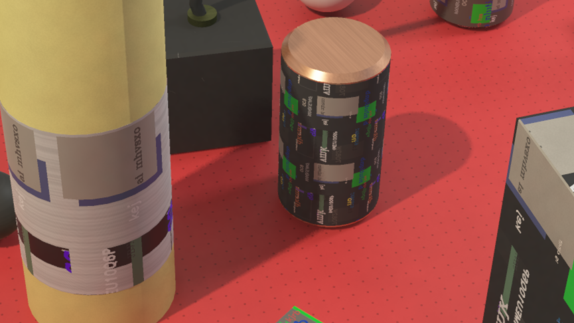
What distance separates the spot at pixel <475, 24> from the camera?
101.5 centimetres

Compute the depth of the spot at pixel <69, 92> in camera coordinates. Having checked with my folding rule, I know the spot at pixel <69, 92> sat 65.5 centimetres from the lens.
65.5 centimetres

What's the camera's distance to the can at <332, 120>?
79 centimetres

